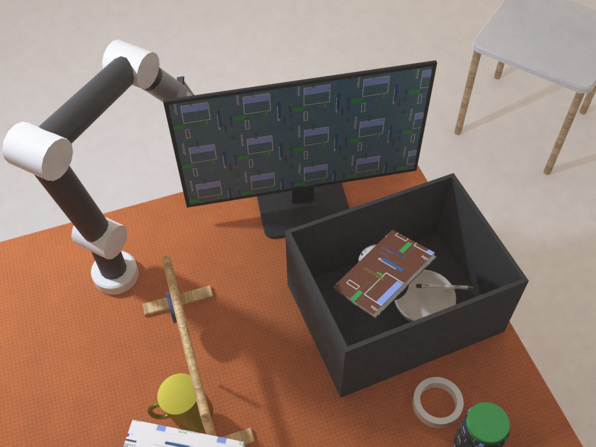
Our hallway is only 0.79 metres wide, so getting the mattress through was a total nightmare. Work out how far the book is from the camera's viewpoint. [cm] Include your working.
True size ≈ 18.2 cm
Edge pixels: (353, 303), (414, 242)
Apparent size = √((414 - 353)² + (303 - 242)²) = 86 px
Focal length ≈ 730 px
Depth = focal length × true size / apparent size = 730 × 18.2 / 86 = 154.5 cm
